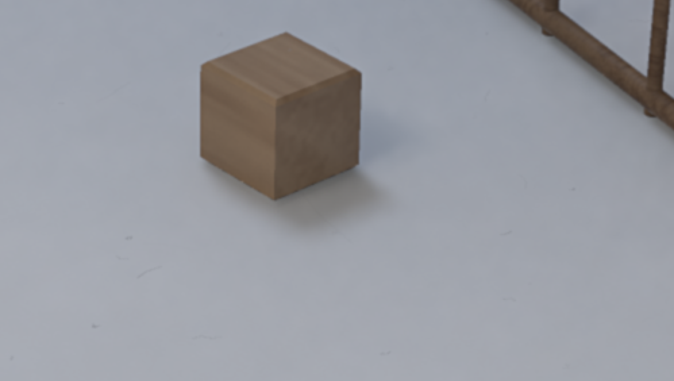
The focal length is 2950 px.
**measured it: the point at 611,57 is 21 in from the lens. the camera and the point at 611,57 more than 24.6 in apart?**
No

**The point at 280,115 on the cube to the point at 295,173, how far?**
0.5 in

